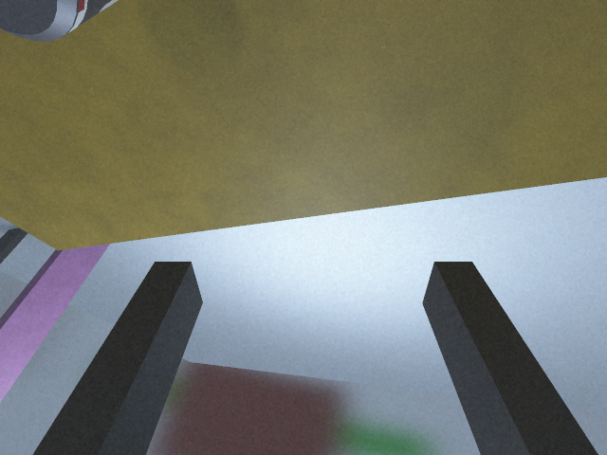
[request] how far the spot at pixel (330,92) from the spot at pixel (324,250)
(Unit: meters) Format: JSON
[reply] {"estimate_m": 1.574}
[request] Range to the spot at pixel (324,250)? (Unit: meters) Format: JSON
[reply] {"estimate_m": 1.796}
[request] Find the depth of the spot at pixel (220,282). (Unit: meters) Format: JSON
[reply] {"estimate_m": 2.469}
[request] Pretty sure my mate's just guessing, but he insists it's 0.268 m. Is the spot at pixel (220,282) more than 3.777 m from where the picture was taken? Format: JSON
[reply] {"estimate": false}
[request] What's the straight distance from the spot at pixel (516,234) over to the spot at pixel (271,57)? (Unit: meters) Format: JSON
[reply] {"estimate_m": 1.5}
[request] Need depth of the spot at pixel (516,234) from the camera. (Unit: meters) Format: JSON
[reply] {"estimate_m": 1.373}
